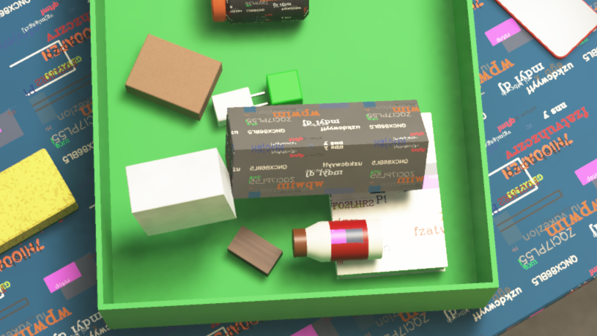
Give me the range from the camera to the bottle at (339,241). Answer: Somewhere near 1.72 m.
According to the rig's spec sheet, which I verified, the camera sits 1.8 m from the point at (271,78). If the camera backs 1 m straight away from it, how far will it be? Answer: That would be 2.8 m.
